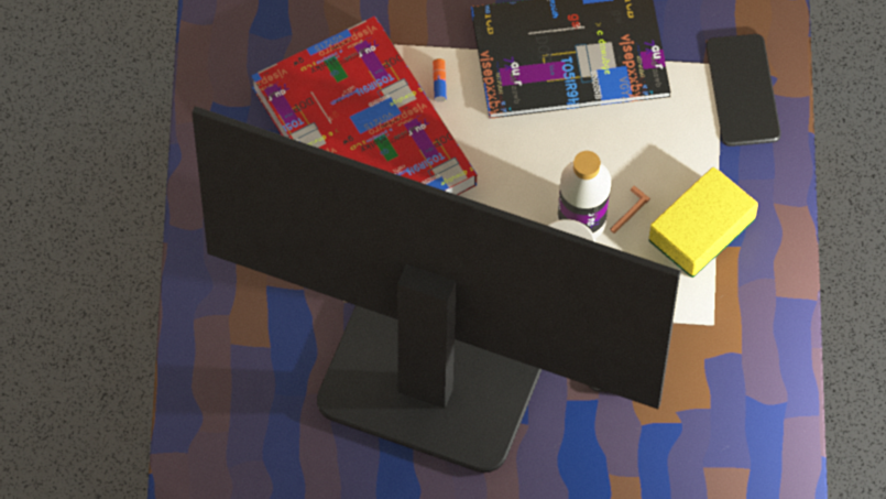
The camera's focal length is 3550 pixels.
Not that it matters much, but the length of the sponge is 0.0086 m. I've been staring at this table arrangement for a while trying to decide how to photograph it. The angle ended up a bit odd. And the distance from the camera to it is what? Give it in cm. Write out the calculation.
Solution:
0.0086 m can't be right, so I'll go by the picture.
Actual span ≈ 11.4 cm
Edge pixels: (666, 256), (739, 187)
Span in the image = √((739 - 666)² + (256 - 187)²) = 100 px
Distance from the camera = focal length · actual span / span in the image = 3550 · 11.4 / 100 = 404.7 cm
